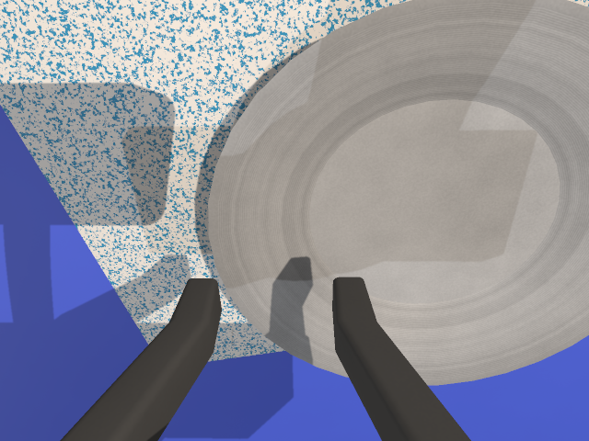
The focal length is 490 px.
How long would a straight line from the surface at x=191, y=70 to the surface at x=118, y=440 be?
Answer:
110 mm
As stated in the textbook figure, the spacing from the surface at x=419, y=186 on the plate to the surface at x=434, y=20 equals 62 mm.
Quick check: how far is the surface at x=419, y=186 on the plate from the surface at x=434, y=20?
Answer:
62 mm
